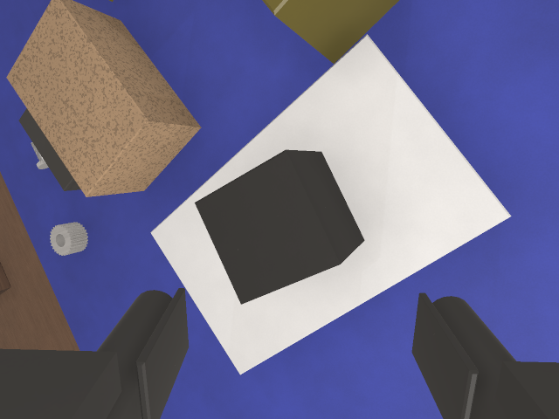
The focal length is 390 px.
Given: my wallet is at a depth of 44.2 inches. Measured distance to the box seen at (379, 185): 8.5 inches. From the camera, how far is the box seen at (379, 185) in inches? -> The camera is separated from the box seen at (379, 185) by 8.5 inches.
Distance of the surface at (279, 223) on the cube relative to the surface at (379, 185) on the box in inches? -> The direct distance between the surface at (379, 185) on the box and the surface at (279, 223) on the cube works out to 2.7 inches.
